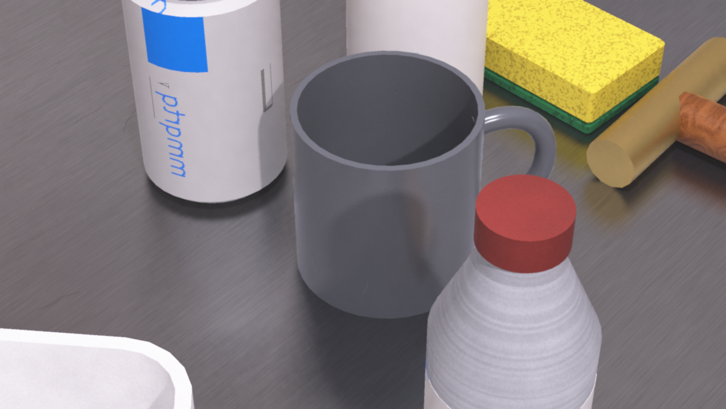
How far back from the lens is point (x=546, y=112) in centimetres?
~74.2 cm

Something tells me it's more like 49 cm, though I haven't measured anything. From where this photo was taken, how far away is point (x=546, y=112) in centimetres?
~74.2 cm

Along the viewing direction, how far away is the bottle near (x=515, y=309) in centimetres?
~43.3 cm

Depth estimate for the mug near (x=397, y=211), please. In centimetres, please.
~59.1 cm

